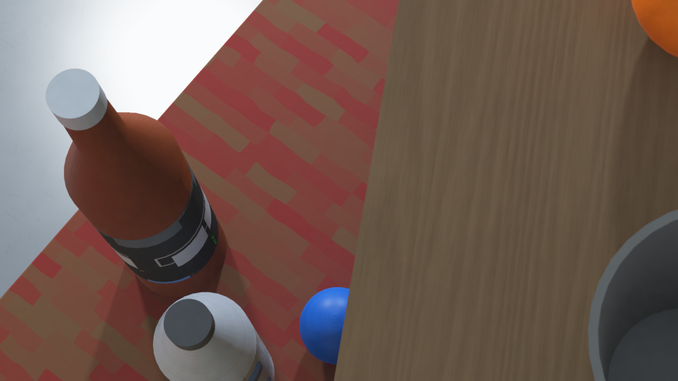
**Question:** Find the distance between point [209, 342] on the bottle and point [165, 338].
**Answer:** 3.4 cm.

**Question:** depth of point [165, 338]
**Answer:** 76.2 cm.

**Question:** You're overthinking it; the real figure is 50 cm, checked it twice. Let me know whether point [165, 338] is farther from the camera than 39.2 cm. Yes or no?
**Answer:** Yes.

